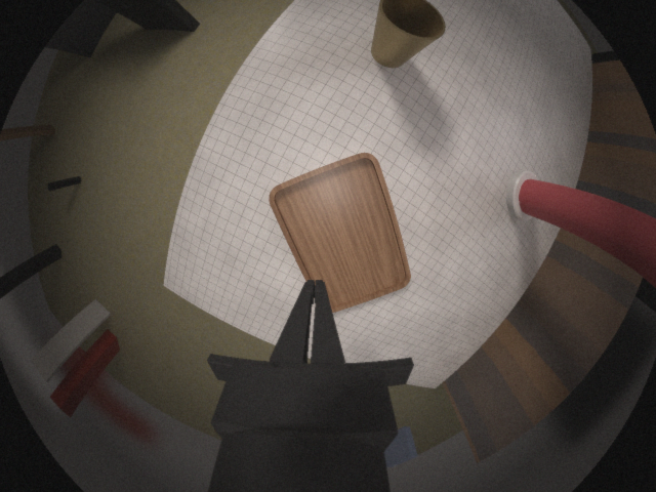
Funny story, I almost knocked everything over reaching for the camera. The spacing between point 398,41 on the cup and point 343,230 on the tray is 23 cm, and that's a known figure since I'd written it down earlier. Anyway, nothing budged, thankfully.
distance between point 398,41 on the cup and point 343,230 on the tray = 23 cm.
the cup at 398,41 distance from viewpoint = 13 cm.
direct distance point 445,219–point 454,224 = 2 cm.
